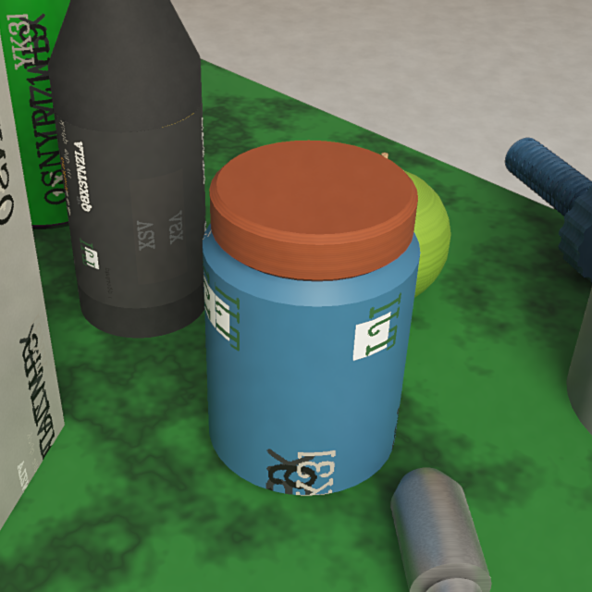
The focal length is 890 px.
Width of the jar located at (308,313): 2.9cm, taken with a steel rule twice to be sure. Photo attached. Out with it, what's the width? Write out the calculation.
Physical size: about 2.9 cm (given)
No estimate is needed, so the answer is 2.9 cm.
